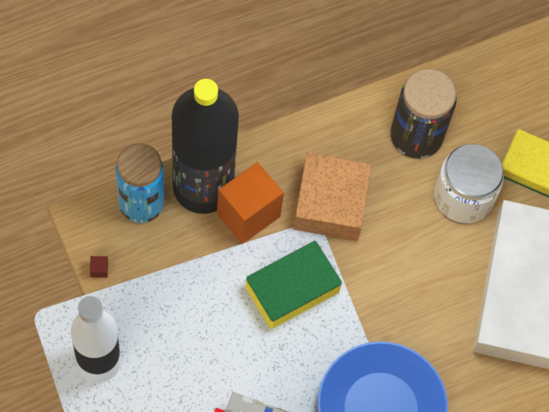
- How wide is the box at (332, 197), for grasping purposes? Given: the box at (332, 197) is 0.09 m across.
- 0.09 m
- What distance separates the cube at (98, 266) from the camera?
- 2.2 m
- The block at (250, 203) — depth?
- 2.17 m
